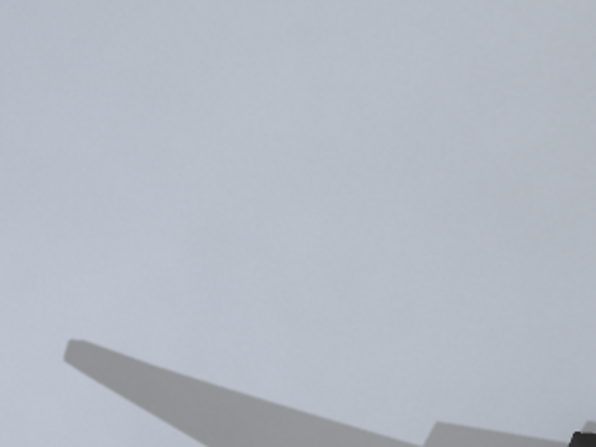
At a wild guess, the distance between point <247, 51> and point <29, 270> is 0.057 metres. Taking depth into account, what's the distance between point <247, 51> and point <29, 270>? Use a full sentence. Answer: As the crow flies, point <247, 51> to point <29, 270> is 0.058 metres.
